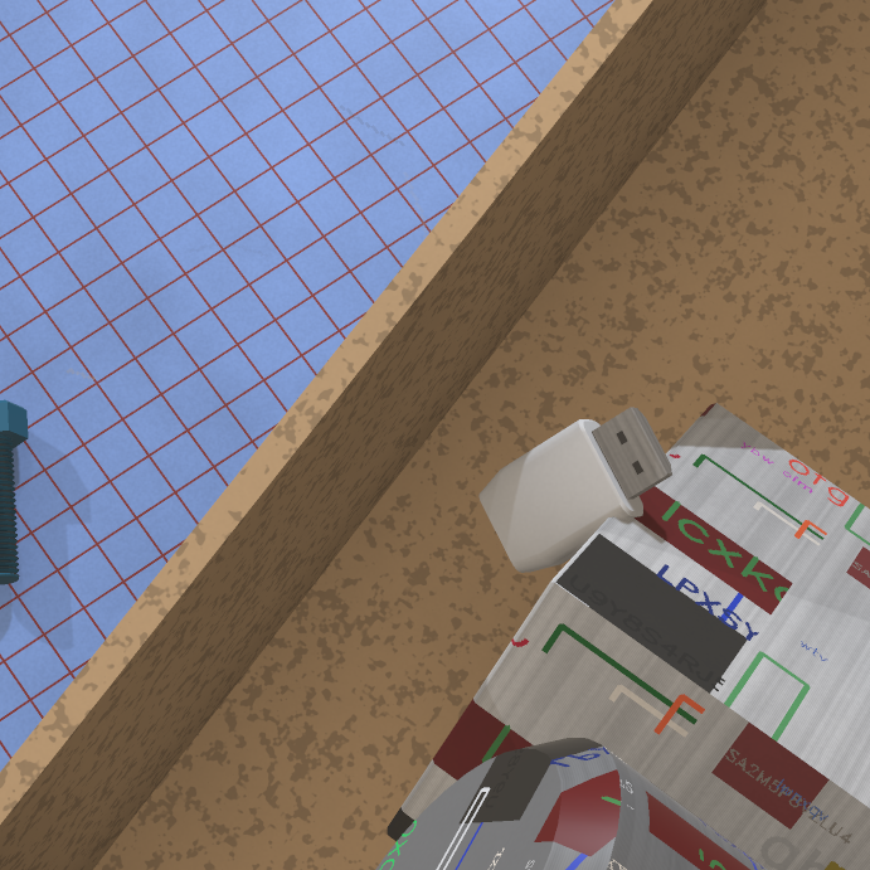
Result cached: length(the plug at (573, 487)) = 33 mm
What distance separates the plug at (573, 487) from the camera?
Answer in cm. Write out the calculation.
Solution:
Physical span: about 3.3 cm, as given
Opposite edges: (498, 535), (656, 439)
Span in the image = sqrt((656 - 498)^2 + (535 - 439)^2) = 185 px
Focal length: about 2650 px
Depth = focal length * physical span / span in the image = 2650 * 3.3 / 185 = 47.3 cm
